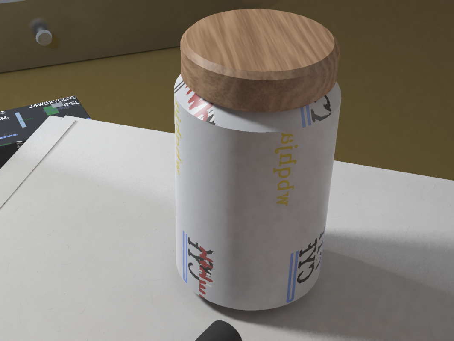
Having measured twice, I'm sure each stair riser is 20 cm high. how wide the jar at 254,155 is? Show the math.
Distance ≈ 28.1 cm
Opposite edges: (175, 159), (333, 159)
Span in the image = 333 − 175 = 158 px
Focal length ≈ 770 px
Real span = distance × span in the image ÷ focal length = 28.1 × 158 ÷ 770 = 5.8 cm
